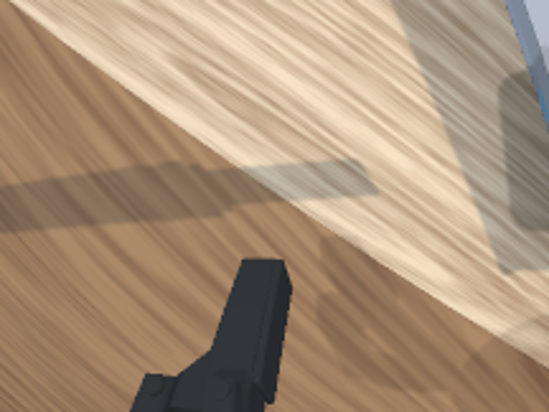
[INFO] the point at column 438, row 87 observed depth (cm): 11.9
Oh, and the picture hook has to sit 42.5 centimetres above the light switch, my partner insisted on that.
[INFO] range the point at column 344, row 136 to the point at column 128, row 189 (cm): 7.4
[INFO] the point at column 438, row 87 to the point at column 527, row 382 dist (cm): 12.8
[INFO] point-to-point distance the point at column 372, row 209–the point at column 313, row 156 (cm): 2.4
